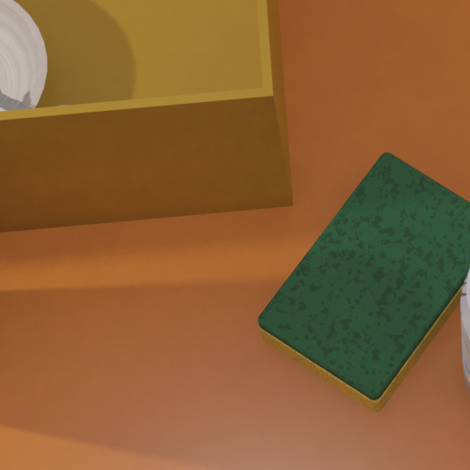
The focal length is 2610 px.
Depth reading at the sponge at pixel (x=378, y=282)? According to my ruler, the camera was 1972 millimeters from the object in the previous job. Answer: Close to 1190 millimeters.
